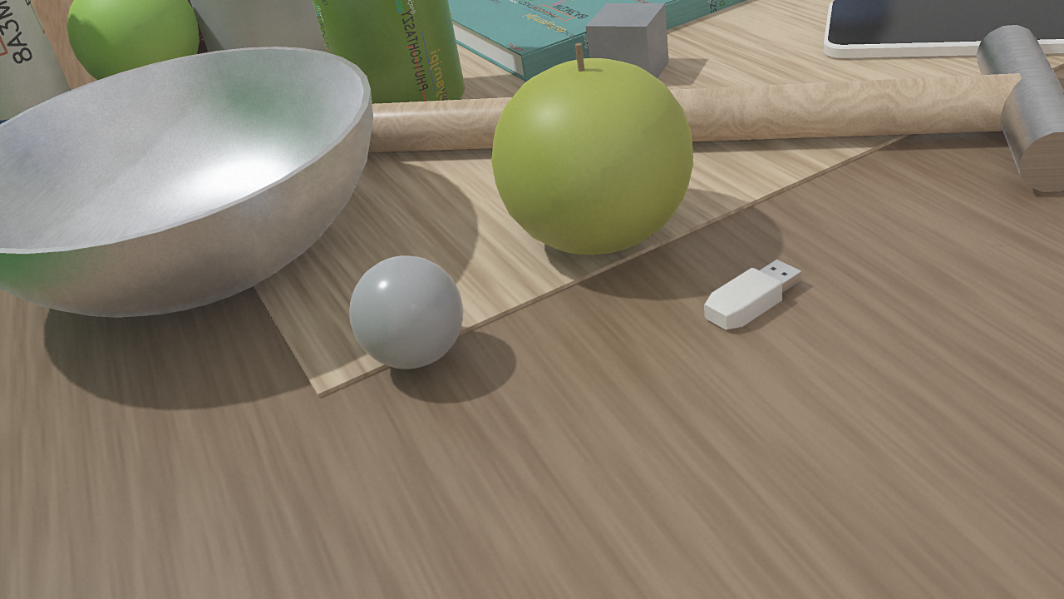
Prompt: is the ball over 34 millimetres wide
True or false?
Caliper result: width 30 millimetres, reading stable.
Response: False.

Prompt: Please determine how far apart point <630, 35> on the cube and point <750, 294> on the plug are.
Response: ~163 millimetres.

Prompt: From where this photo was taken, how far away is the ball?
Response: ~249 millimetres.

